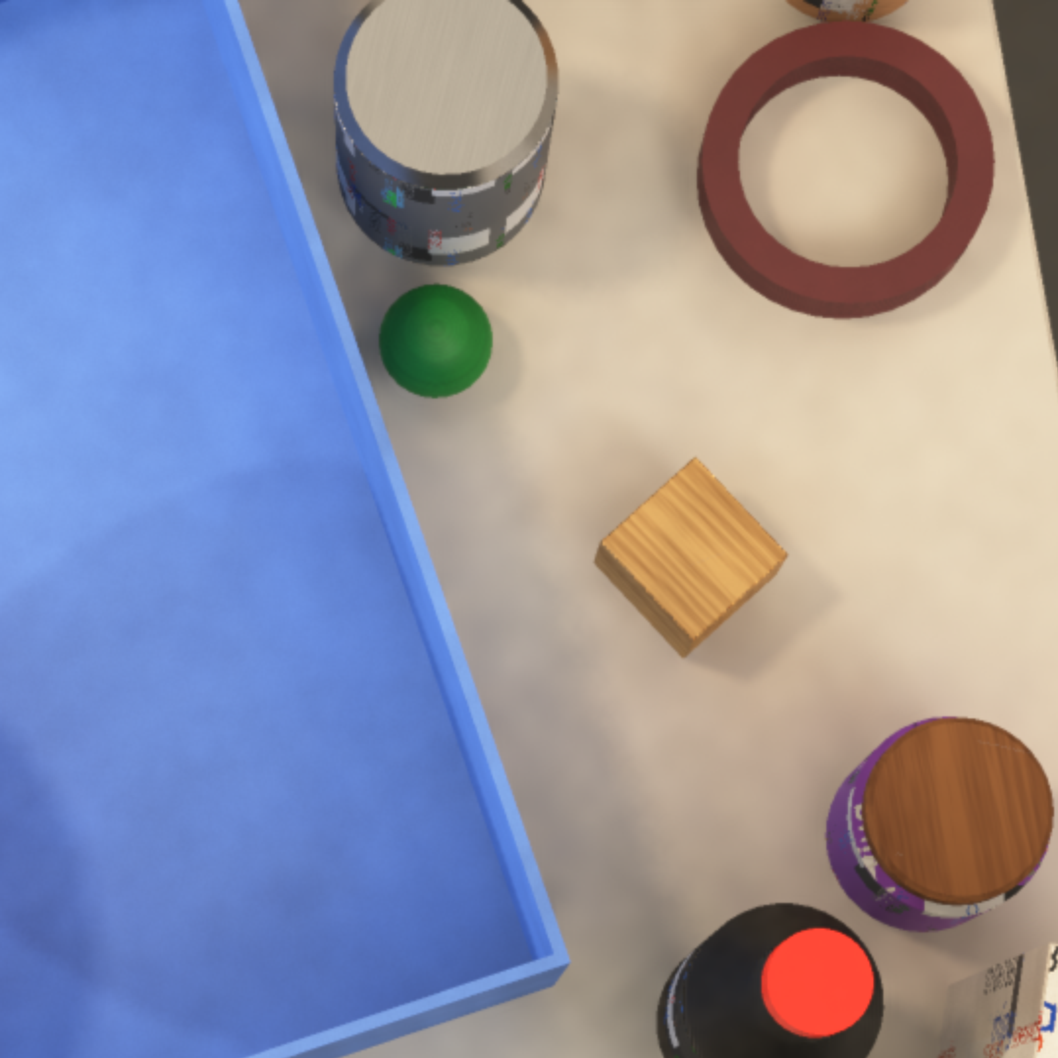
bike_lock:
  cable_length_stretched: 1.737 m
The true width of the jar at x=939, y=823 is 0.063 m.
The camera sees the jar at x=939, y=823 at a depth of 1.228 m.
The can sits 1.258 m from the camera.
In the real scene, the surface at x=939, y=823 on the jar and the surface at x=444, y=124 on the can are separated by 0.277 m, point to point.
